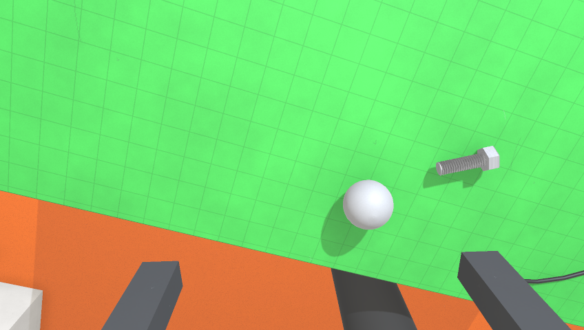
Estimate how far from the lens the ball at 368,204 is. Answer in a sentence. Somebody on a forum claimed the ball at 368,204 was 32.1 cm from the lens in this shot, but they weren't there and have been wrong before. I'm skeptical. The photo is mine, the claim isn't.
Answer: The ball at 368,204 sits about 28.3 cm away.
